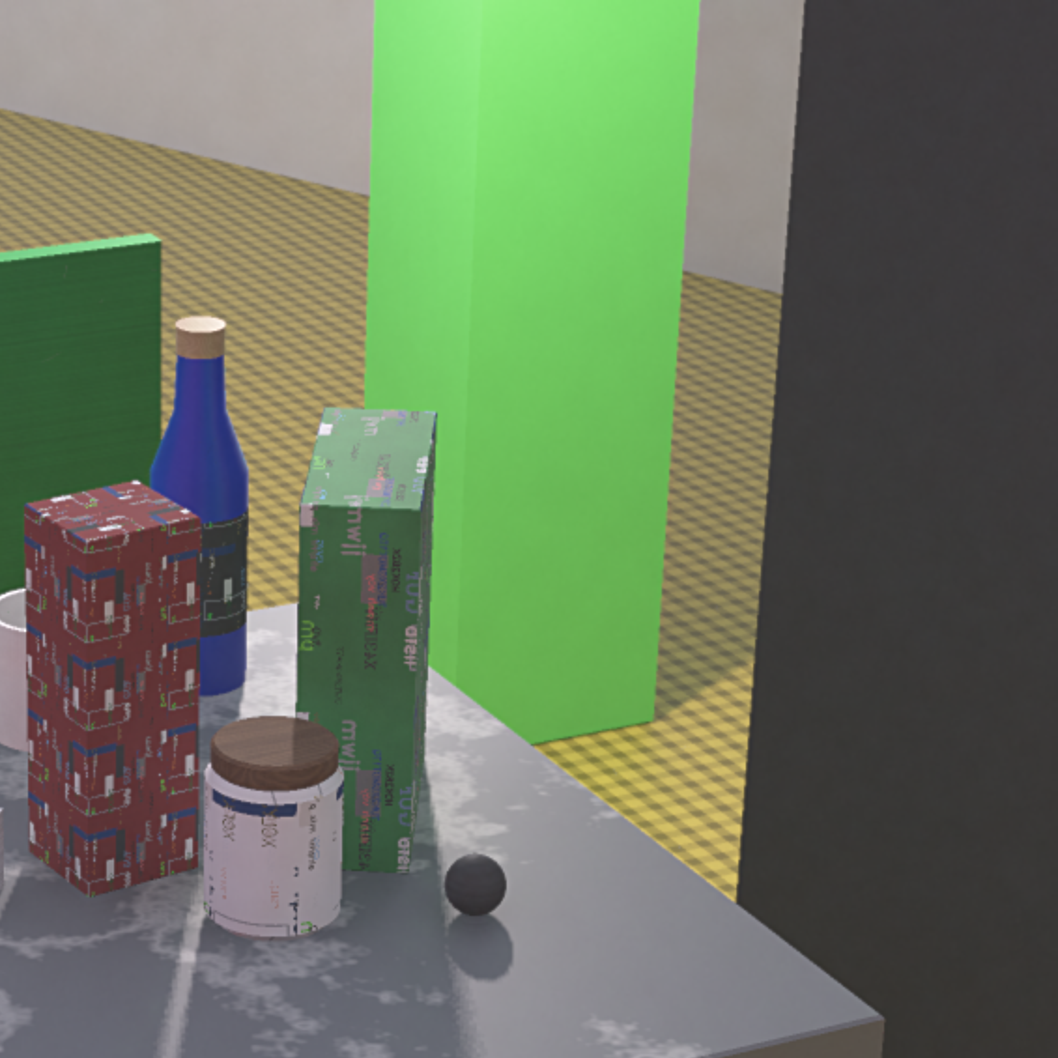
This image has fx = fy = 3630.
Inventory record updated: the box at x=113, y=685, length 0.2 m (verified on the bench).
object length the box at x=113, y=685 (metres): 0.2
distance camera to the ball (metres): 1.8
